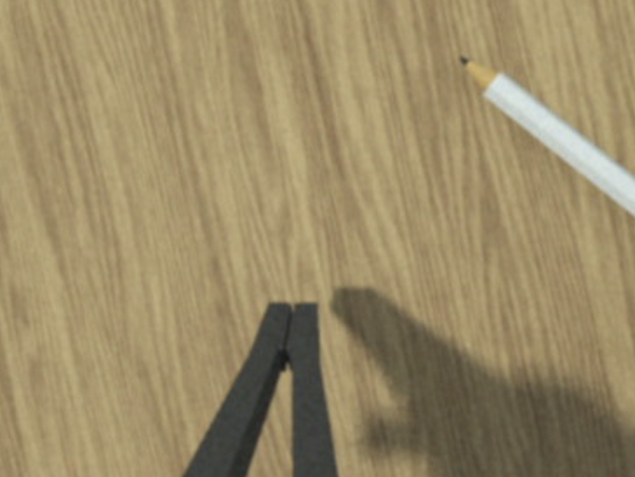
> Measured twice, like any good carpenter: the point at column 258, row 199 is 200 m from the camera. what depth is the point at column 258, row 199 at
I think there's been a mix-up: it looks like 203 millimetres, not 200 m.
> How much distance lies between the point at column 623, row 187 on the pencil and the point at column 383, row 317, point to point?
99 millimetres
